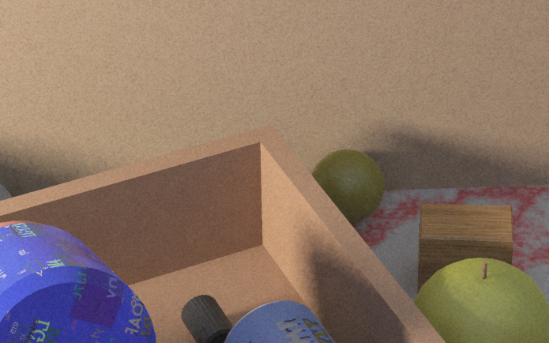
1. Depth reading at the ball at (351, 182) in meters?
1.088m
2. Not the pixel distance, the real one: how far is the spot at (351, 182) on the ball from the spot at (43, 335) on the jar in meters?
0.286m
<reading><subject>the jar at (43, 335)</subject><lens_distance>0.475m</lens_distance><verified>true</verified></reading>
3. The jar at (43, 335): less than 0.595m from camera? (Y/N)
Y
